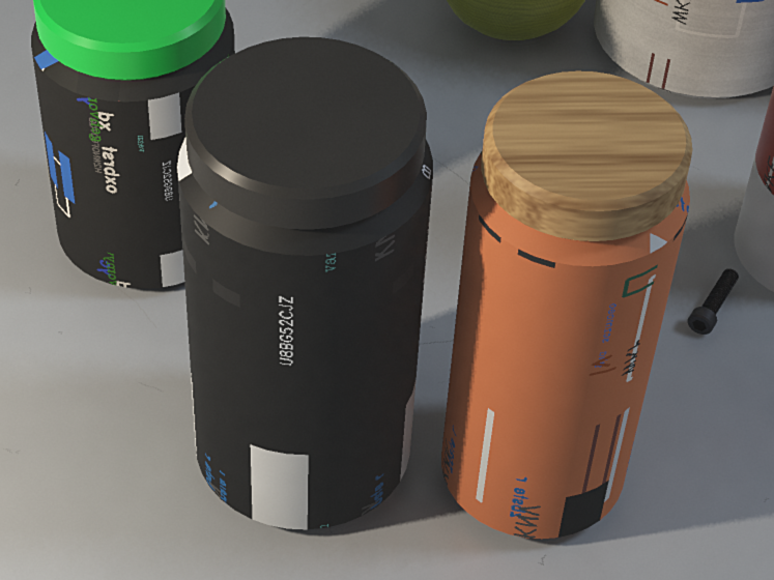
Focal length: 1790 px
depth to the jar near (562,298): 48.6 centimetres
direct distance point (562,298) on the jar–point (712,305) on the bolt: 16.7 centimetres
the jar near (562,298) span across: 5.8 centimetres
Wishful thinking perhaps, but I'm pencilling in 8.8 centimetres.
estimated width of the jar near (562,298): 5.8 centimetres
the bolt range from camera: 63.3 centimetres
